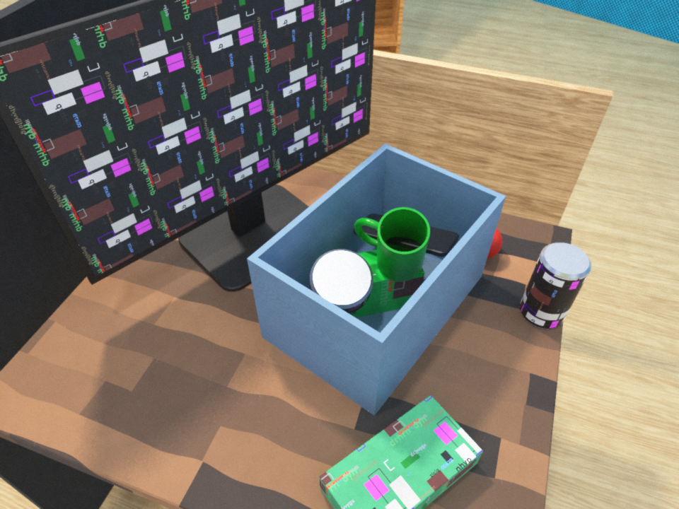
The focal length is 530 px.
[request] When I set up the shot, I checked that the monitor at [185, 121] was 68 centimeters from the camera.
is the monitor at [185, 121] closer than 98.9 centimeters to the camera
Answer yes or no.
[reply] yes
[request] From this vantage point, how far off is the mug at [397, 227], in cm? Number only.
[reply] 72.2
